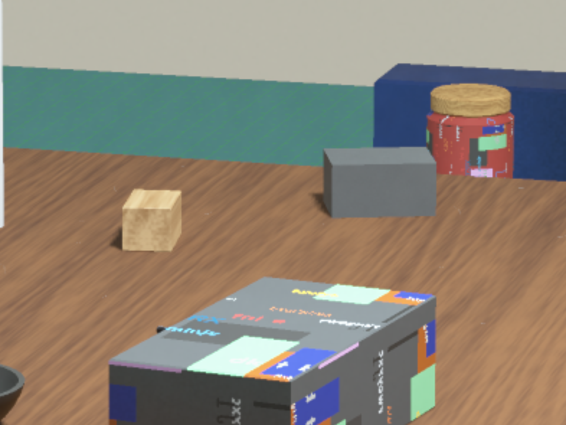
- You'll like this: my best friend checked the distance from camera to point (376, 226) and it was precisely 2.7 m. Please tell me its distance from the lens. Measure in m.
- The camera is 2.7 m from point (376, 226).
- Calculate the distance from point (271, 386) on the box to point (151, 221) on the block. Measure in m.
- It comes to 0.48 m.
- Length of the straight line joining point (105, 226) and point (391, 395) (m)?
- 0.46 m
